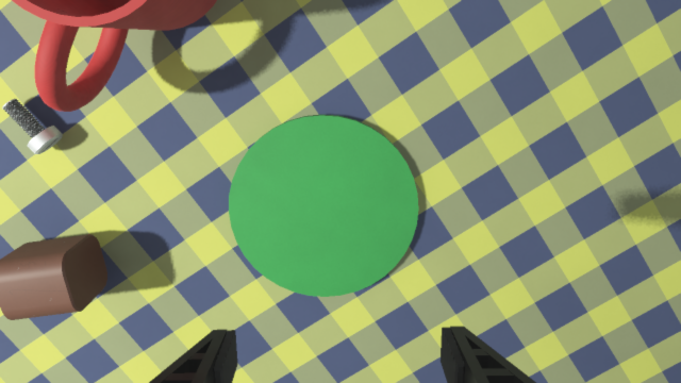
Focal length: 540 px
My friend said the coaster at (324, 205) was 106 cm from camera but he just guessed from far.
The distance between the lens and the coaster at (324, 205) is 27 cm.
